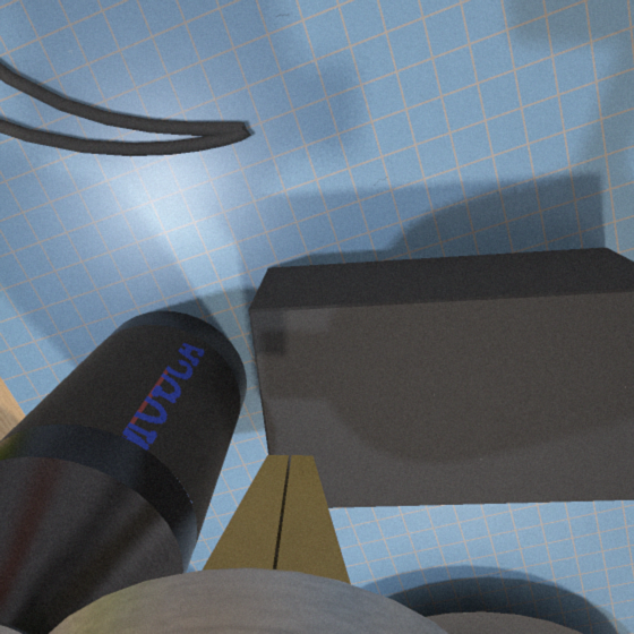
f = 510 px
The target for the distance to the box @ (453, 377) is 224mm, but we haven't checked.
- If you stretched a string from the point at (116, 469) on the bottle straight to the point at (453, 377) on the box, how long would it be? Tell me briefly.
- About 103mm.
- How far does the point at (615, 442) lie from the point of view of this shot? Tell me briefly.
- Estimated at 170mm.
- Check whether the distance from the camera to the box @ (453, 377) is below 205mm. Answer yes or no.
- Yes.
